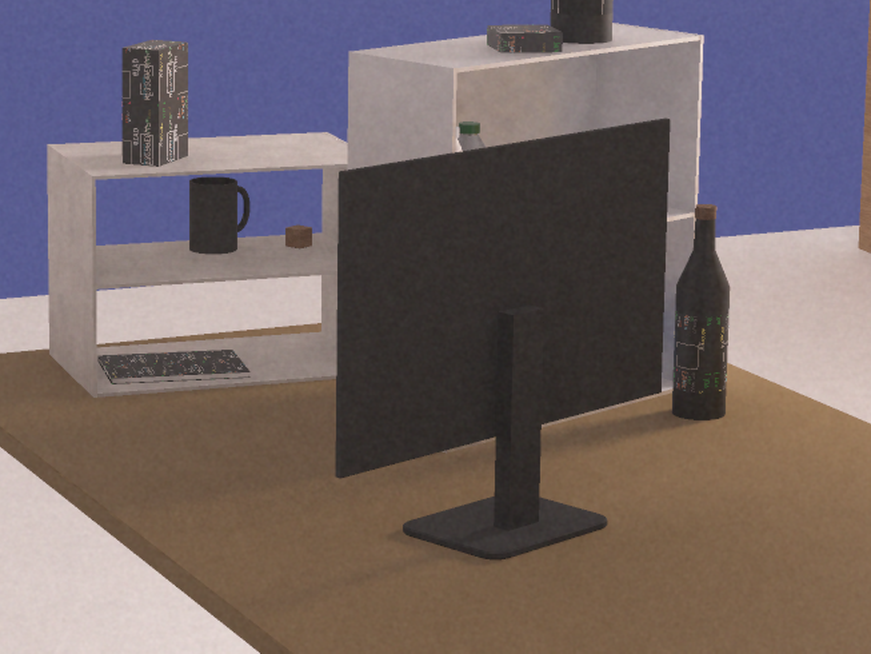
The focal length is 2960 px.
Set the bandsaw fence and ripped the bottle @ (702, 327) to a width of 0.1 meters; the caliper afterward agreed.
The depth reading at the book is 5.83 meters.
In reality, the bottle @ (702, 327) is 0.1 meters wide.
